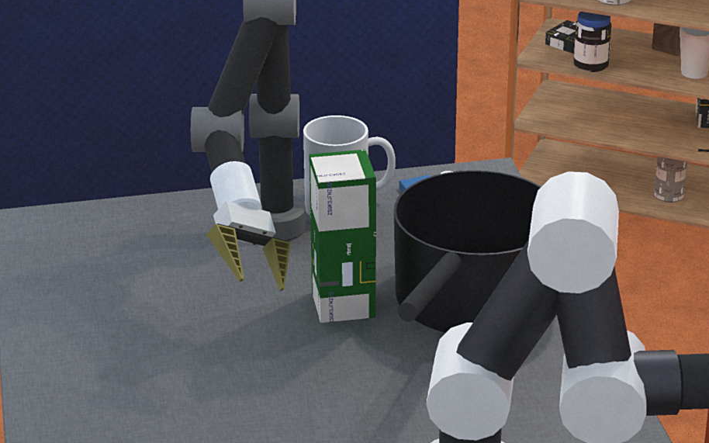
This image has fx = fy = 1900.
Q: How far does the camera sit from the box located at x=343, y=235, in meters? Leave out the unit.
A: 2.2
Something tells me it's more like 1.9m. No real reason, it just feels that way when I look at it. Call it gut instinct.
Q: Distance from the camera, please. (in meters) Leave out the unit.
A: 2.2
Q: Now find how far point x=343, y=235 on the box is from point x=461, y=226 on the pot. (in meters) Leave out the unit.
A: 0.2
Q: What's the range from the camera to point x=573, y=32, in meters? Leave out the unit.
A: 4.1
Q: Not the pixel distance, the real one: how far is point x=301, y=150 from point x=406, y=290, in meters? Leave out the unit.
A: 0.7
